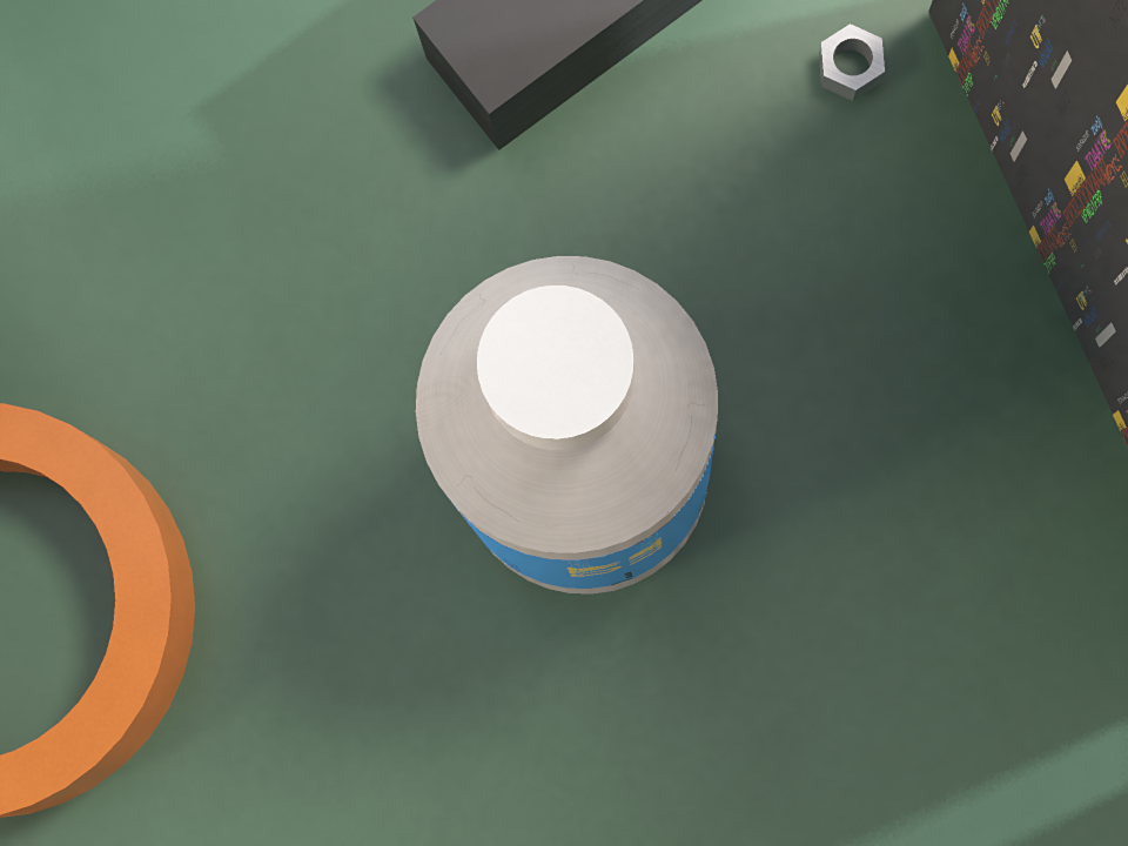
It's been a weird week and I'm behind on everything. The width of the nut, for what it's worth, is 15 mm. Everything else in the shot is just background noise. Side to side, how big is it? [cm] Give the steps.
True size = 1.5 cm (your figure)
There's nothing to calculate: the width is 1.5 cm.
